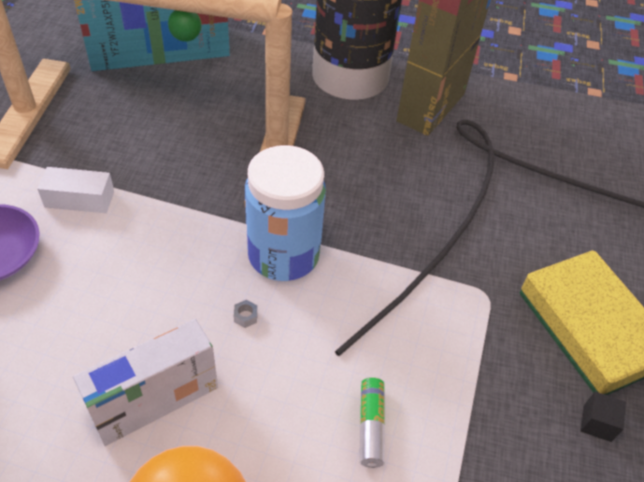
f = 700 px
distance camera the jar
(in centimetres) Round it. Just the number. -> 54
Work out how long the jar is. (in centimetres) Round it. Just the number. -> 12
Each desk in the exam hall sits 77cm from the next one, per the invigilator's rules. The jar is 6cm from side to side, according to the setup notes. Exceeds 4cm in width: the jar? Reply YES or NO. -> YES
